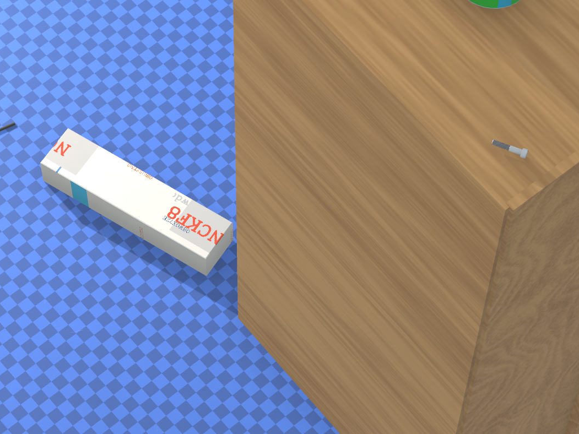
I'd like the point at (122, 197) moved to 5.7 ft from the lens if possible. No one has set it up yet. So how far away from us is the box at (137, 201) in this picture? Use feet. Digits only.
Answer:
6.7
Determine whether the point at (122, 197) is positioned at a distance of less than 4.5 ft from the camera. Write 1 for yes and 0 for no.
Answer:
0
